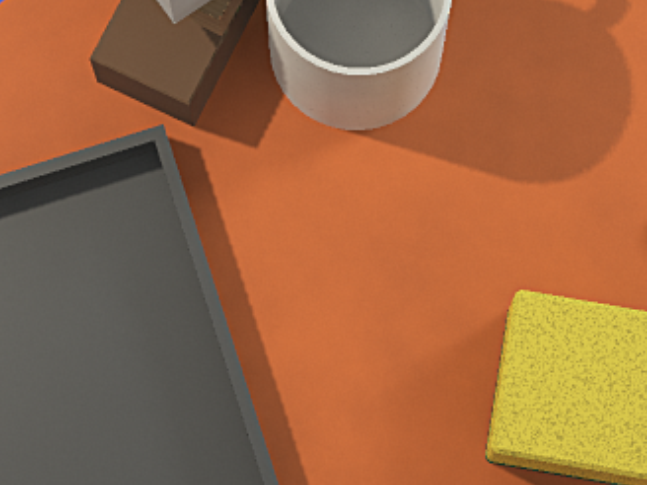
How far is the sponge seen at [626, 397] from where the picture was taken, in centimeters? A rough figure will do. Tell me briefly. 94 centimetres.
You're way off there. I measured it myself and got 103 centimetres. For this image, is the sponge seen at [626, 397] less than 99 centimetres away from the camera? No
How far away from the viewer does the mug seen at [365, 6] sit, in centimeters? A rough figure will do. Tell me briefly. 111 centimetres from the camera.
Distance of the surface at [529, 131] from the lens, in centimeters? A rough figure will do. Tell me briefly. 110 centimetres.
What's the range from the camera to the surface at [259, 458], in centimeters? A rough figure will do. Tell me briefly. 104 centimetres.
